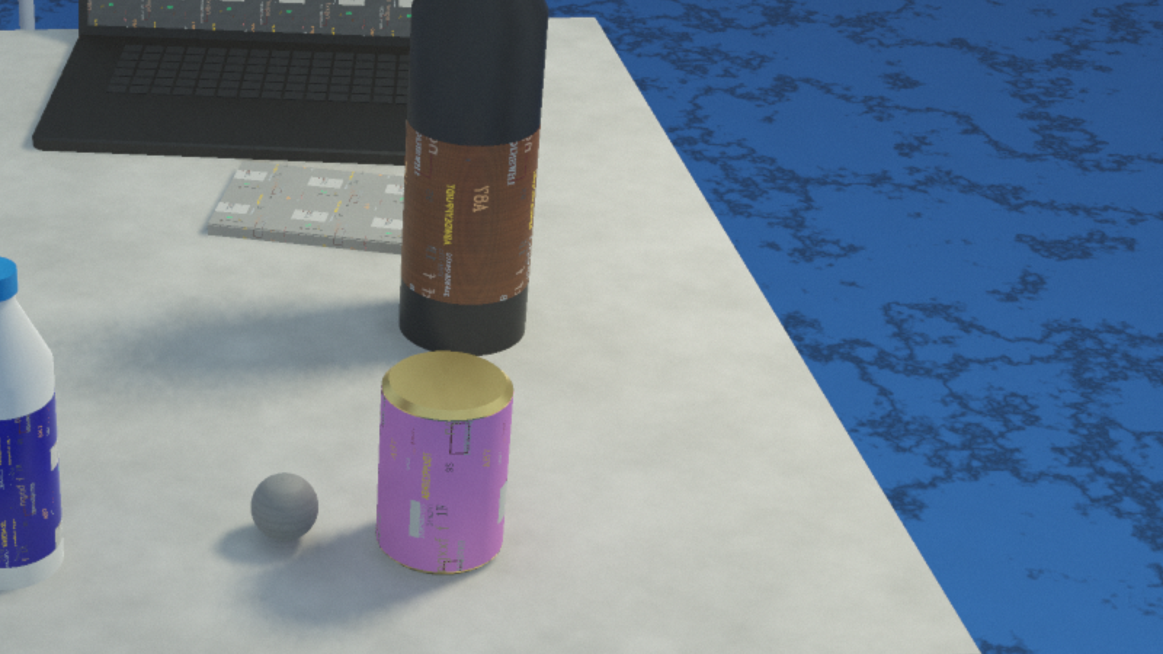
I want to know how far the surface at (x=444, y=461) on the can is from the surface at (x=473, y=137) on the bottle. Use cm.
I get 27.2 centimeters.

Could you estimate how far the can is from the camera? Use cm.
I'd say 114.7 centimeters.

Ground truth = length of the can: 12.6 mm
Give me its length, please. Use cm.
It looks closer to 12.6 centimeters, so I'd double-check that 12.6 mm.

